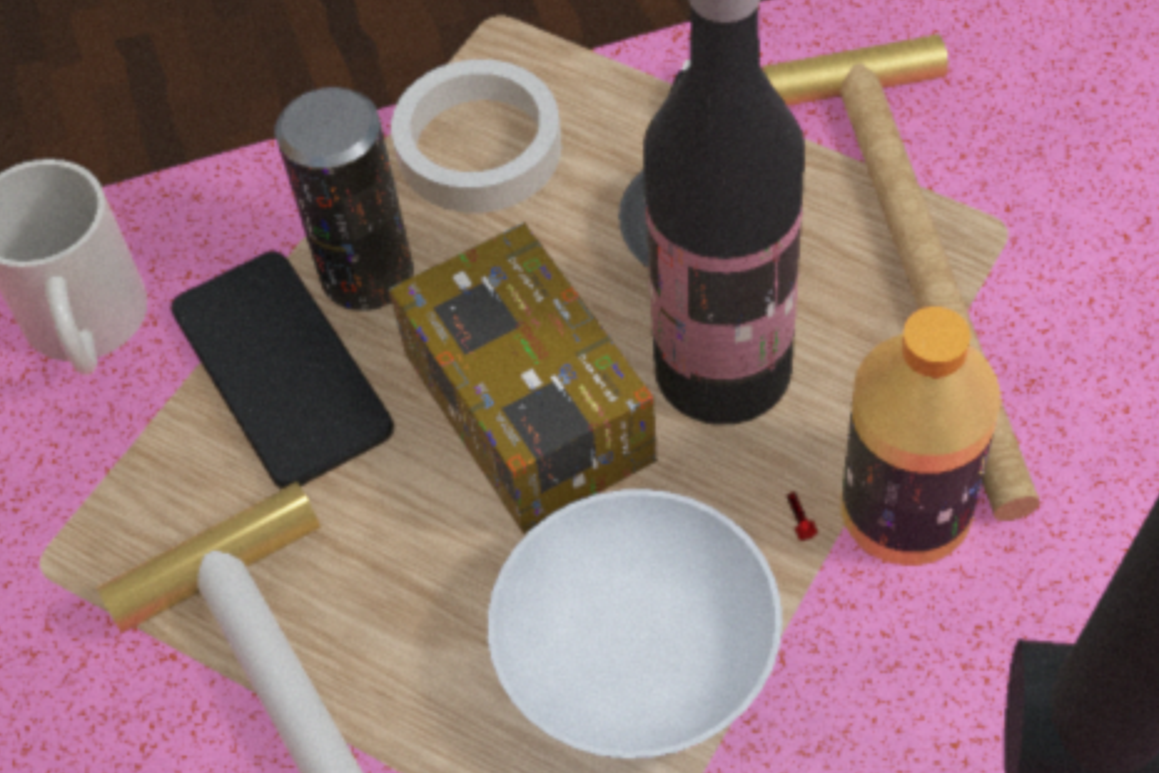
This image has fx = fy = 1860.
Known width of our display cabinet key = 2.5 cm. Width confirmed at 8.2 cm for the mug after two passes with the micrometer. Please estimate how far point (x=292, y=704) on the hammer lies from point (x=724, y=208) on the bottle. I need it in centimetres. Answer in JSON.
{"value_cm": 37.3}

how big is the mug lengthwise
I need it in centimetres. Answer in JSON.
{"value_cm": 13.3}

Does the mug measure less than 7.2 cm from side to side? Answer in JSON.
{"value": false}

